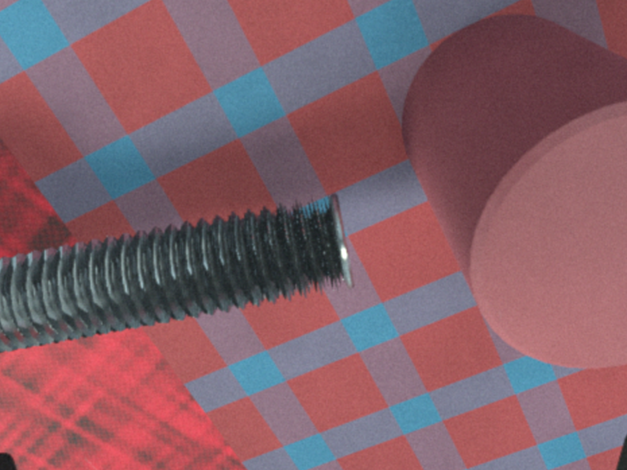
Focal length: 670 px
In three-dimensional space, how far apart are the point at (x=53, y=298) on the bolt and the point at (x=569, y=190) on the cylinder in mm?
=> Estimated: 94 millimeters.
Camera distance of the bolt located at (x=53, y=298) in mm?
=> About 127 millimeters from the camera.
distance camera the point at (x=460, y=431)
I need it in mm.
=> It's roughly 188 millimeters from the lens.
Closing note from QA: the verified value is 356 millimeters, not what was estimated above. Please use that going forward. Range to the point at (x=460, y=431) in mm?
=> That's 356 millimeters.
